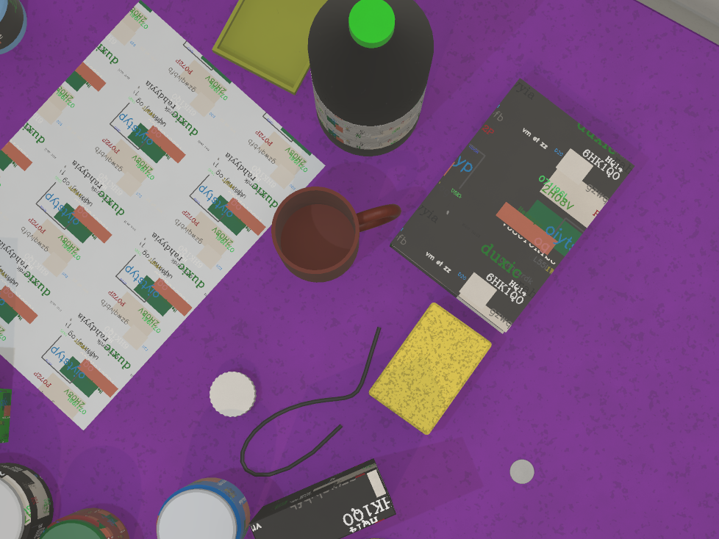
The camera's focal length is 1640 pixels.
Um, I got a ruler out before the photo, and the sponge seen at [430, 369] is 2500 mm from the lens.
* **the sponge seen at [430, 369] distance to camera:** 2500 mm
